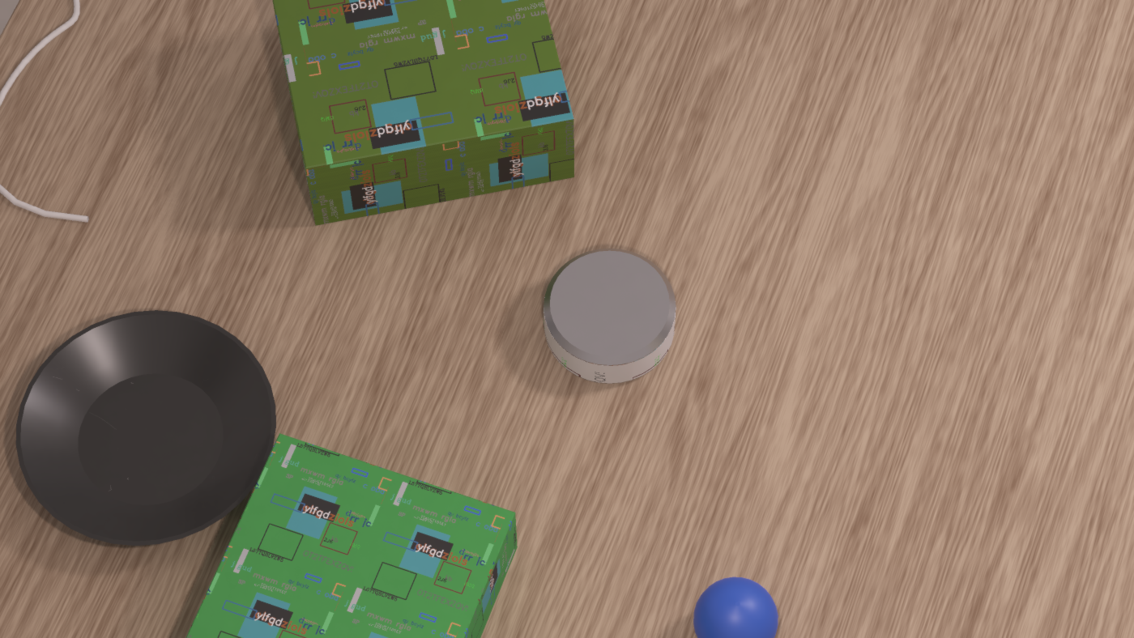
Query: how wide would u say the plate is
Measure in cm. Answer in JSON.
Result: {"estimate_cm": 16}
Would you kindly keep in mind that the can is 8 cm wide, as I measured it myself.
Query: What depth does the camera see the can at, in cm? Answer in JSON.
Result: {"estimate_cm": 168}
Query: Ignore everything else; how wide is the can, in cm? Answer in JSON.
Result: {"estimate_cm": 8}
